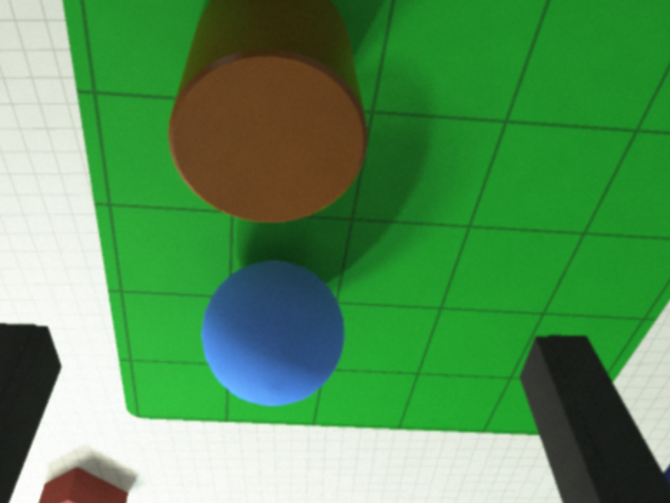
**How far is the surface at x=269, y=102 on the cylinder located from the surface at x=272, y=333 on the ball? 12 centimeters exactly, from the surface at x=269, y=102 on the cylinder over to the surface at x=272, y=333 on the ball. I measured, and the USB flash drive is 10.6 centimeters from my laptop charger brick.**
12 centimeters

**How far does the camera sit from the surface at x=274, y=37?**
Roughly 17.8 centimeters

